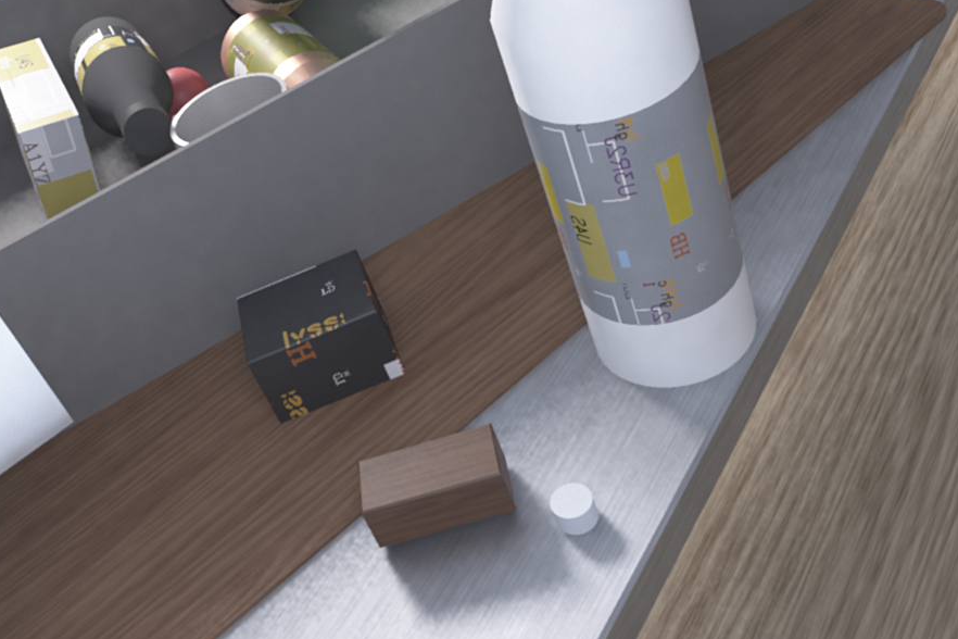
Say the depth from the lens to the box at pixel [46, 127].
748 mm.
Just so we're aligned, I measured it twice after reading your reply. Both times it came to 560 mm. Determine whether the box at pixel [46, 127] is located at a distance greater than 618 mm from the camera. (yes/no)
No.
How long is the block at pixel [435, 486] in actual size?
49 mm.
